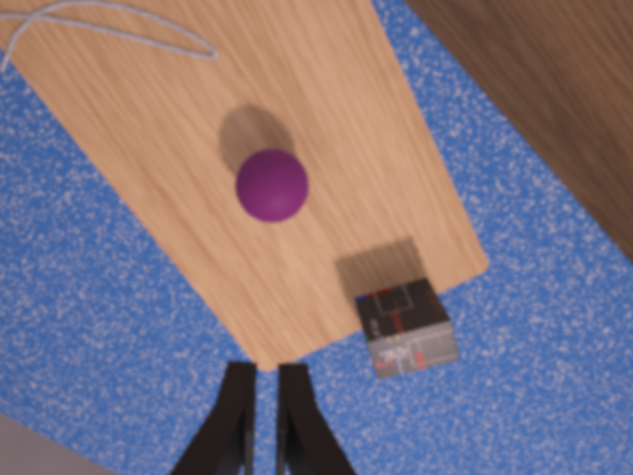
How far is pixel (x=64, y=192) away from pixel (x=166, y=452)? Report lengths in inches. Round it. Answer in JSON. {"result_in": 13}
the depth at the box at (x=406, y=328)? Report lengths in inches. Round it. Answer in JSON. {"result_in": 15}
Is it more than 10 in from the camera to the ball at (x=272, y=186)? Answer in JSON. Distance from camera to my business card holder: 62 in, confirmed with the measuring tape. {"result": true}
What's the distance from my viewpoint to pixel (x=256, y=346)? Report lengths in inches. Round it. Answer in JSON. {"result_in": 18}
